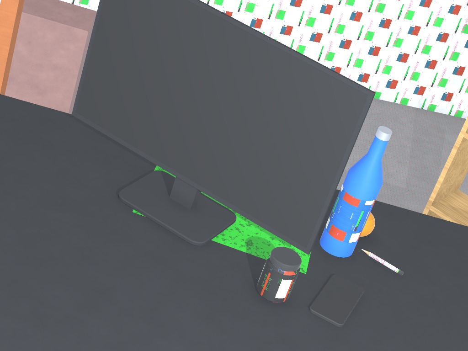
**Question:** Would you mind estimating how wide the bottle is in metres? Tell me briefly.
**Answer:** 0.07 m

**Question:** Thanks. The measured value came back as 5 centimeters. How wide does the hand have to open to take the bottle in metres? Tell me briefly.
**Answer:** 0.05 m

